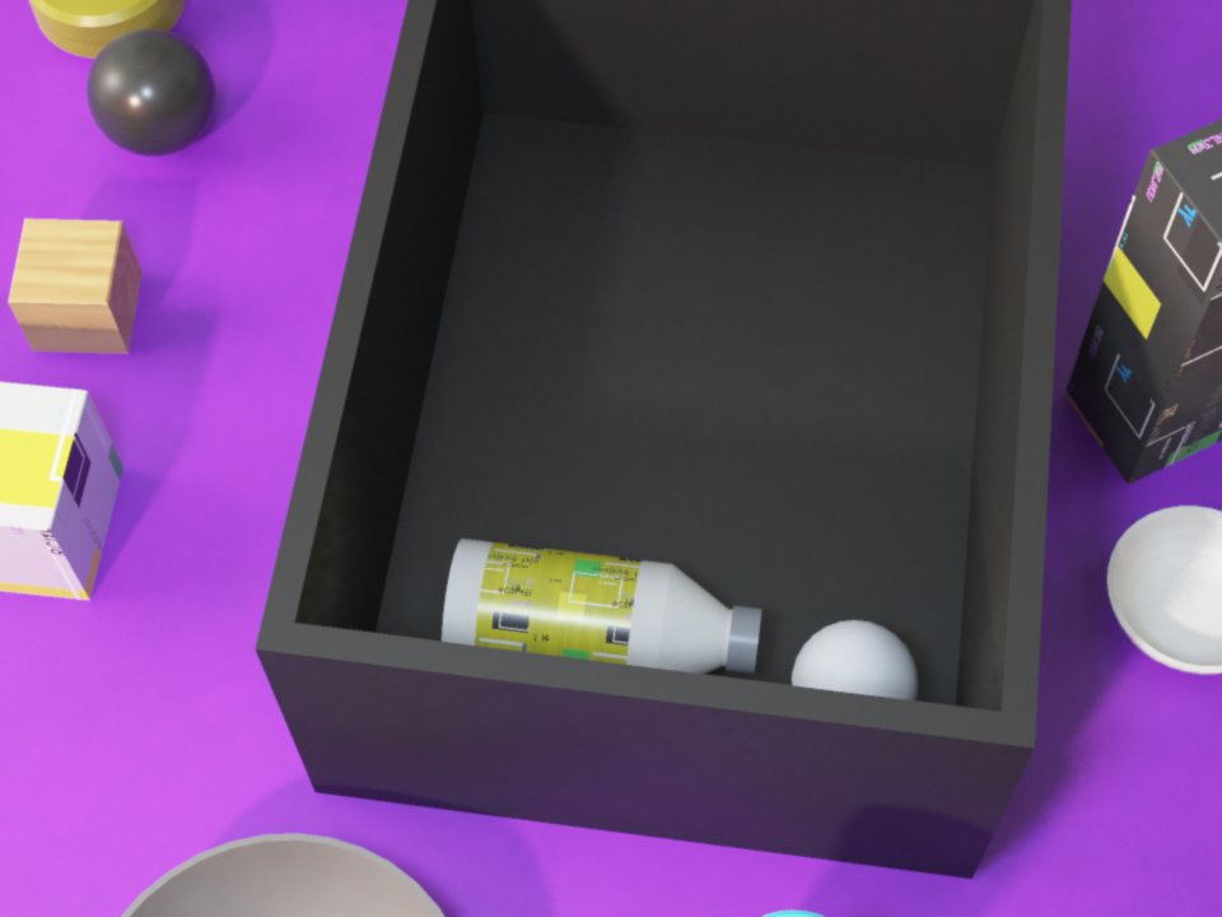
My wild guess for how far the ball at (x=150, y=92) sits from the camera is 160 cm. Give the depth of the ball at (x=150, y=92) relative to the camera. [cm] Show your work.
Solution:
Physical size ≈ 6.5 cm
Edge pixels: (87, 92), (215, 92)
Size in pixels = 215 - 87 = 128 px
Focal length ≈ 2120 px
Distance = focal length * physical size / size in pixels = 2120 * 6.5 / 128 = 107.7 cm
